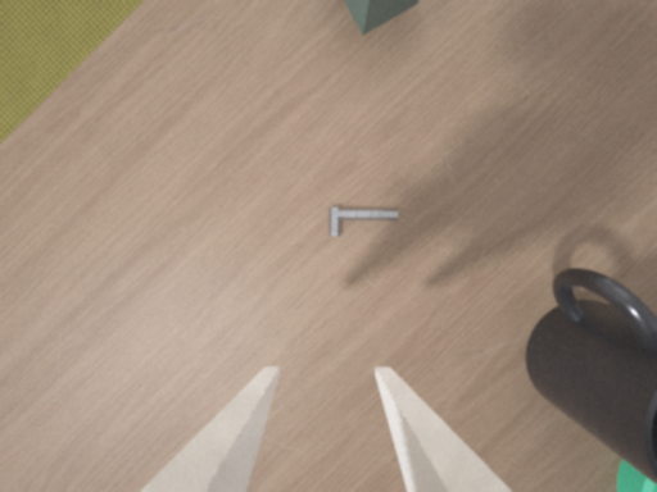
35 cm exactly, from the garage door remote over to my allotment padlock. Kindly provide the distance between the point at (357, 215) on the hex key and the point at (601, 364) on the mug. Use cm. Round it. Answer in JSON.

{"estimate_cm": 15}

